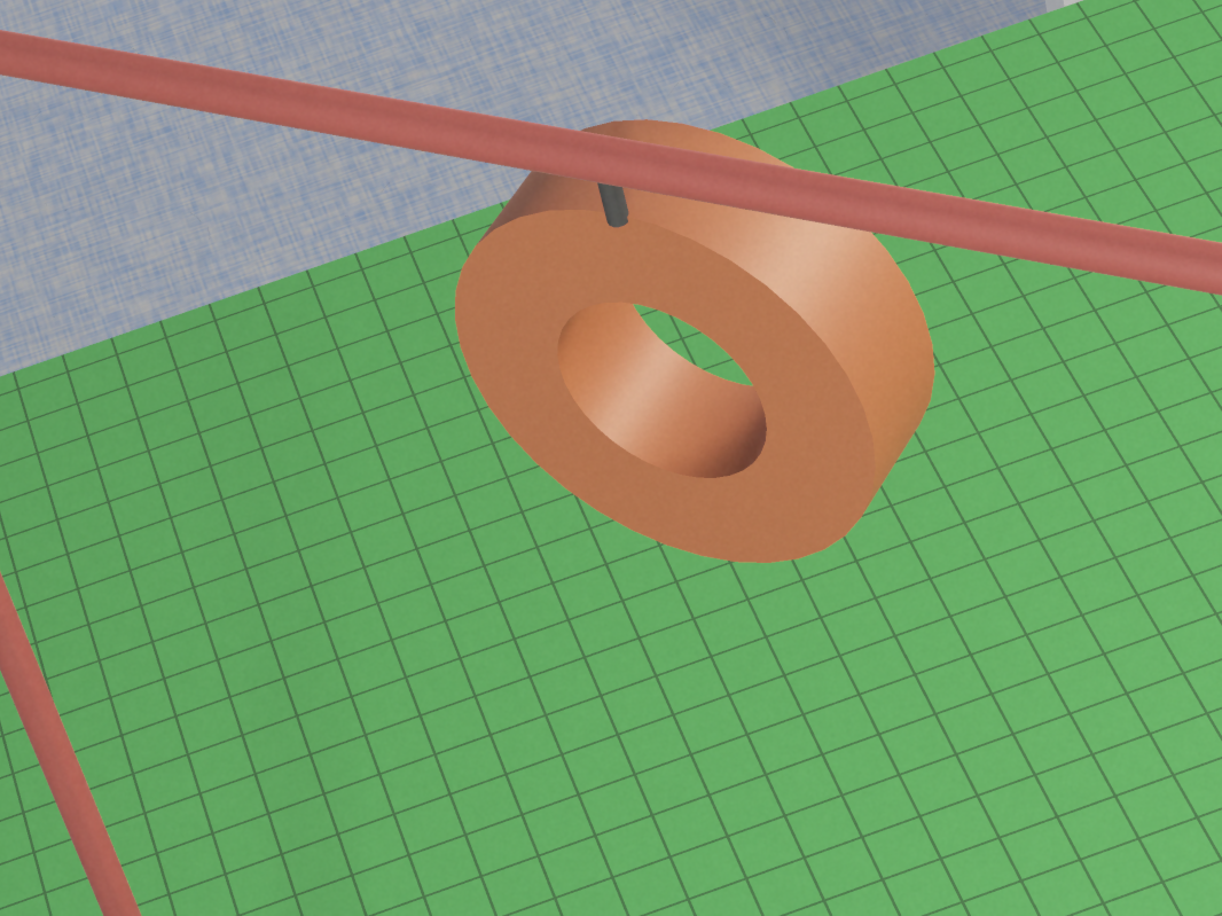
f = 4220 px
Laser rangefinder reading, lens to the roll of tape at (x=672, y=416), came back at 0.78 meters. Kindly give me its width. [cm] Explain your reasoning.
Distance ≈ 78.0 cm (from the question)
Opposite edges: (459, 335), (920, 418)
Span in pixels = sqrt((920 - 459)^2 + (418 - 335)^2) = 468 px
True span = distance * span in pixels / focal length = 78.0 * 468 / 4220 = 8.7 cm
